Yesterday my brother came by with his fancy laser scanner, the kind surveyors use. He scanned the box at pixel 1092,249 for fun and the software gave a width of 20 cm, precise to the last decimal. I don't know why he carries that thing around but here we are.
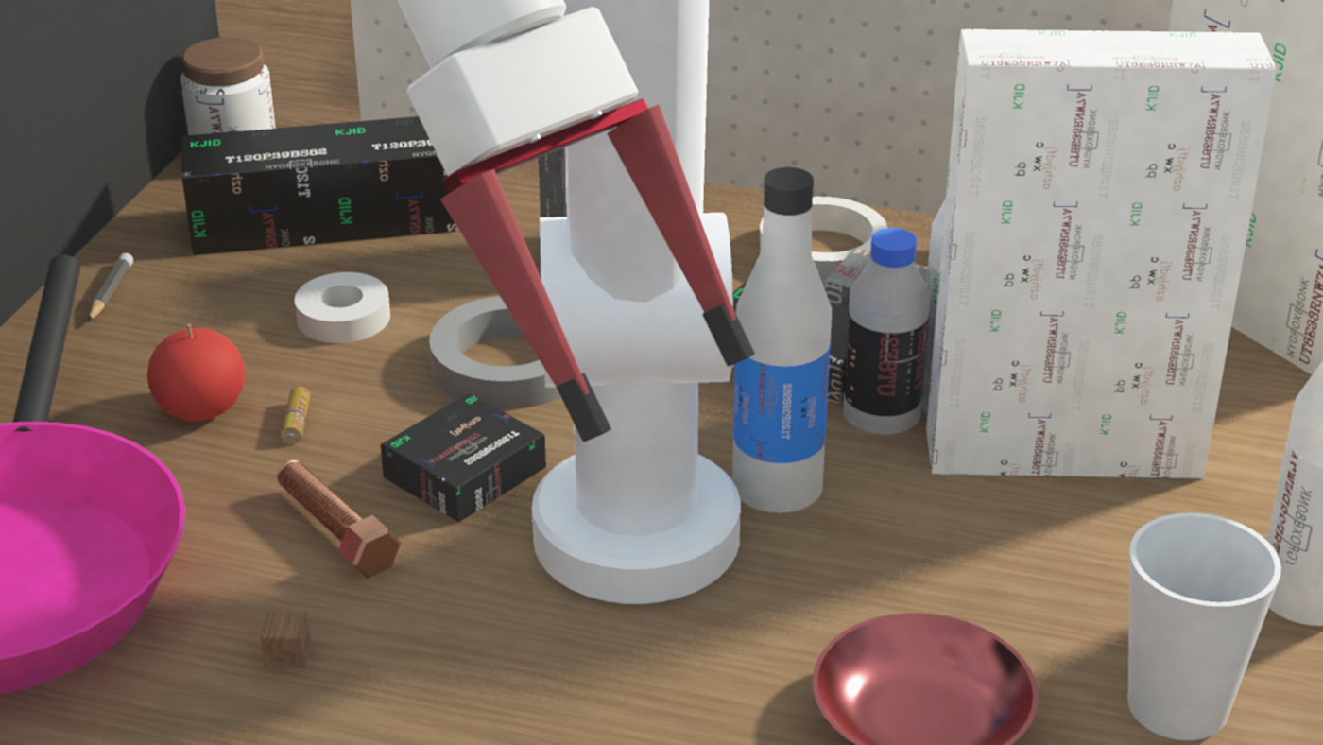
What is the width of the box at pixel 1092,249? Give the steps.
Real span = 20.0 cm (your figure)
There's nothing to calculate: the width is 20.0 cm.
